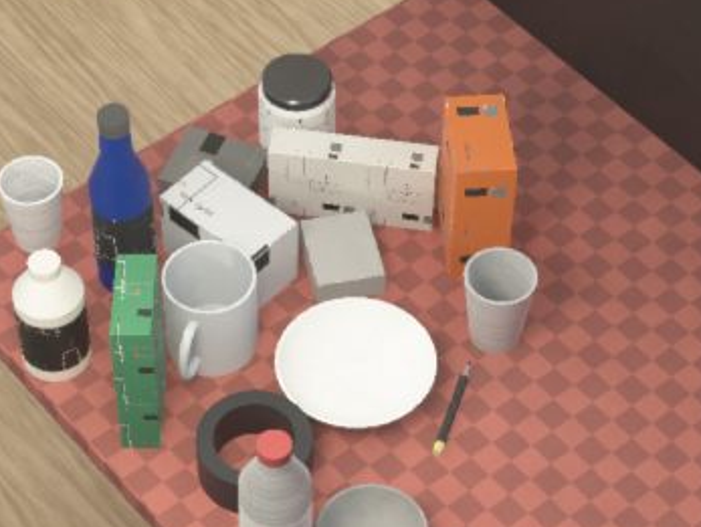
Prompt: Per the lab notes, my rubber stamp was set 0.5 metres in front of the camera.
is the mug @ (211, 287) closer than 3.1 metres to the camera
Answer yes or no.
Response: Yes.

